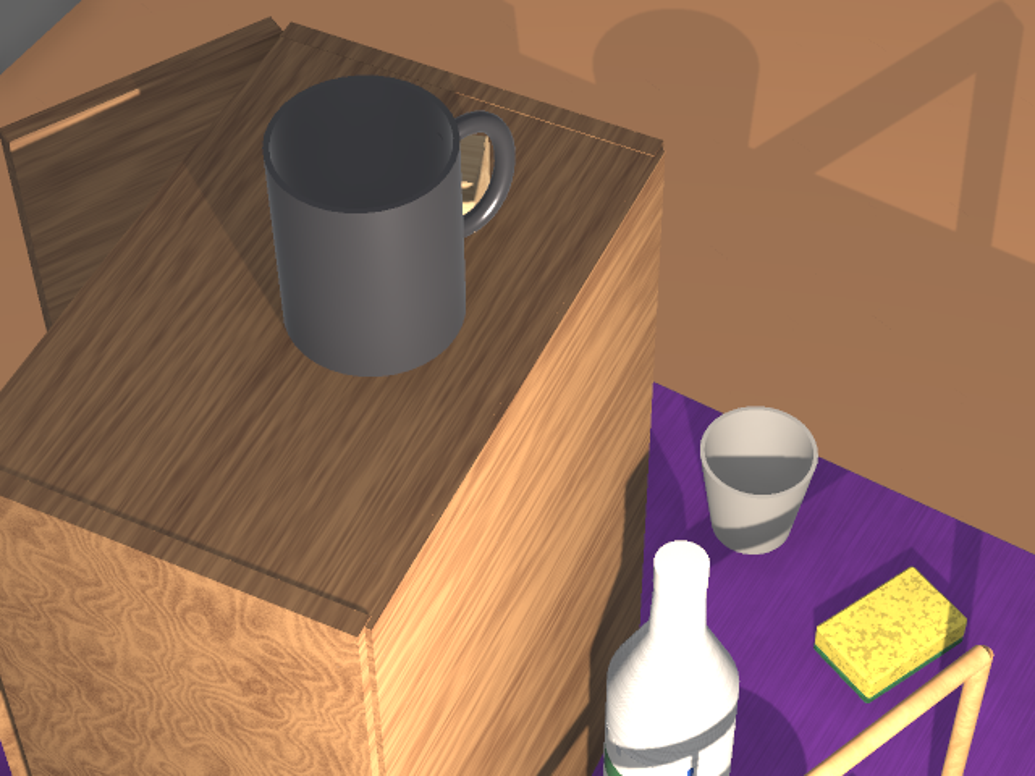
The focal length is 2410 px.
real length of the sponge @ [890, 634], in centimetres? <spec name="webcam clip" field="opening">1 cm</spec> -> 8.9
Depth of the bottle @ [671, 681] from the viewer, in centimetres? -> 134.2
